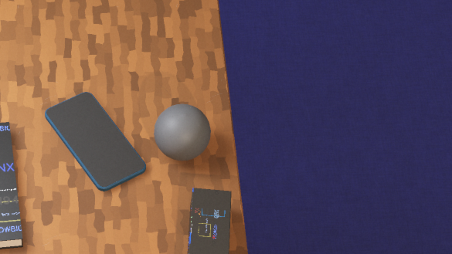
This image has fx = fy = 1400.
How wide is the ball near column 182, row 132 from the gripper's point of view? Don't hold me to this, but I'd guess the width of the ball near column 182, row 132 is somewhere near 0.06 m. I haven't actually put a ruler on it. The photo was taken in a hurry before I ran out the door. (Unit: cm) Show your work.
Distance from the camera ≈ 170.5 cm
Edges: (154, 132), (210, 132)
Apparent span = 210 − 154 = 56 px
True span = distance from the camera × apparent span / focal length = 170.5 × 56 / 1400 = 6.8 cm
